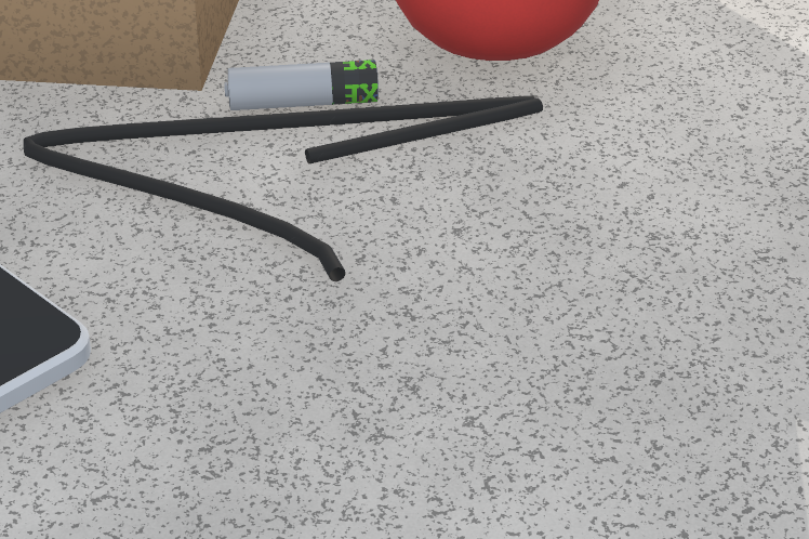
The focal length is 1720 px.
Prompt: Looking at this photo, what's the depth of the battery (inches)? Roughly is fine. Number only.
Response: 22

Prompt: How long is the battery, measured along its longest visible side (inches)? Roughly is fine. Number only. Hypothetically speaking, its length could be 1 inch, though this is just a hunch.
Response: 2

